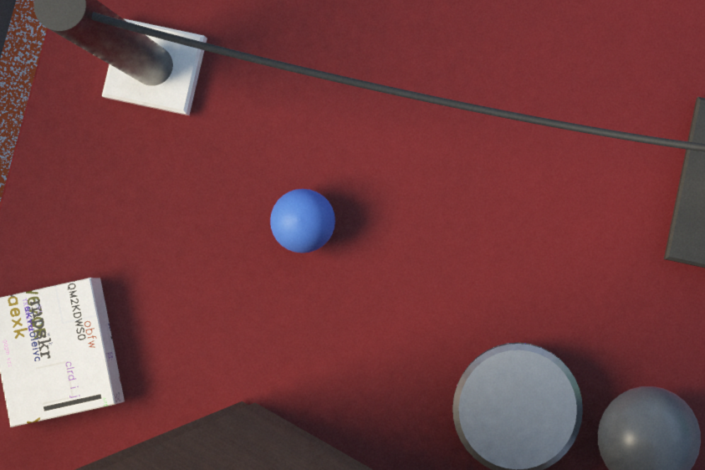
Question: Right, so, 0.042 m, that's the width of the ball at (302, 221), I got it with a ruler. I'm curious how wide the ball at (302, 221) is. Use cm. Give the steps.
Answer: Physical span = 4.2 cm (as stated)
No estimate is needed, so the answer is 4.2 cm.
